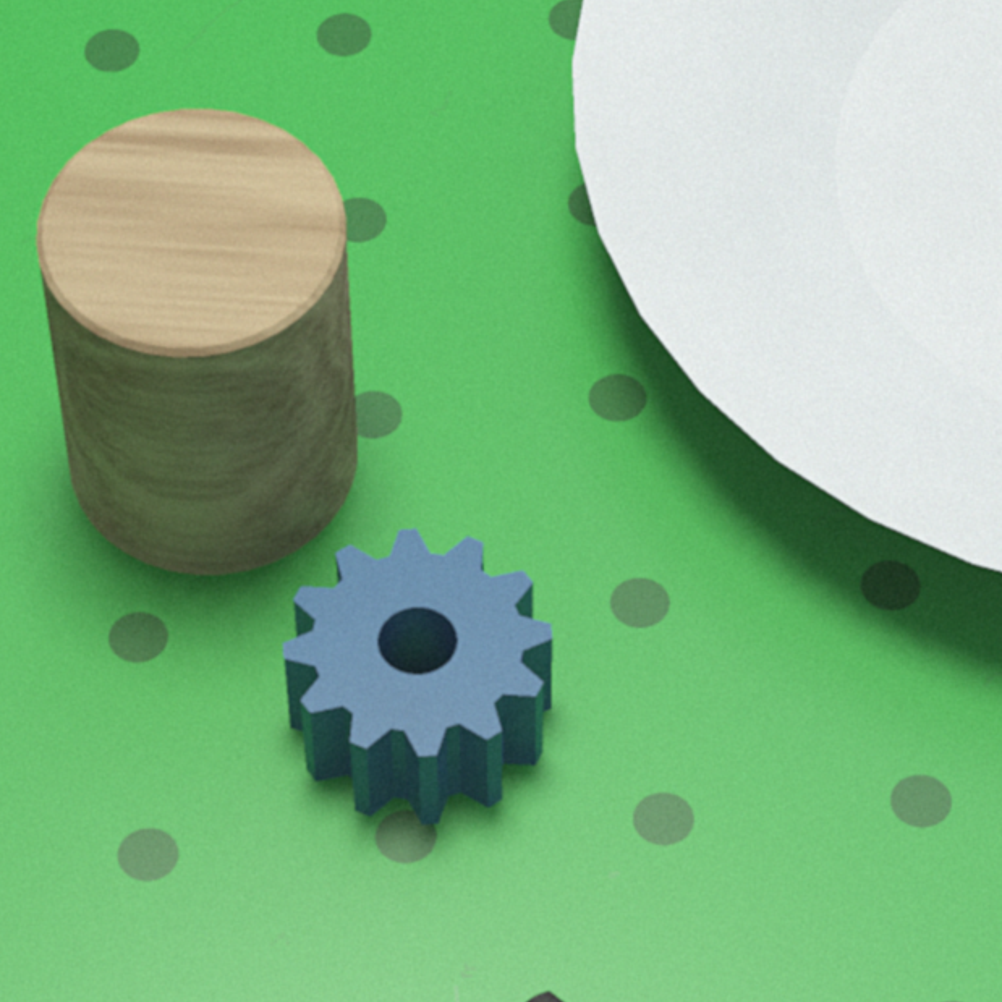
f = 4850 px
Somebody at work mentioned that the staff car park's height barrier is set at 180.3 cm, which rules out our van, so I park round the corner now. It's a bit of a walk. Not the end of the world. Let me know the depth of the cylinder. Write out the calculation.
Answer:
True size: about 6.3 cm
Edge pixels: (173, 110), (240, 570)
Apparent size = sqrt((240 - 173)^2 + (570 - 110)^2) = 465 px
Depth = focal length * true size / apparent size = 4850 * 6.3 / 465 = 65.7 cm
